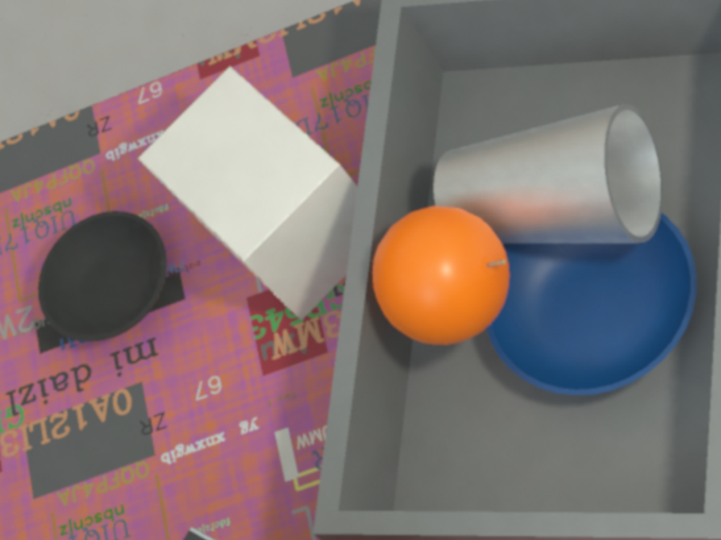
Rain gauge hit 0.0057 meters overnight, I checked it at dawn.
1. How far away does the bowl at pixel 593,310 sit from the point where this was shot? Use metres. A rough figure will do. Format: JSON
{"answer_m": 1.1}
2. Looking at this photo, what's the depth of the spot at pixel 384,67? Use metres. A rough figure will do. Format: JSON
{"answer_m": 1.12}
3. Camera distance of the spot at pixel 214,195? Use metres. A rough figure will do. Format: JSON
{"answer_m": 1.12}
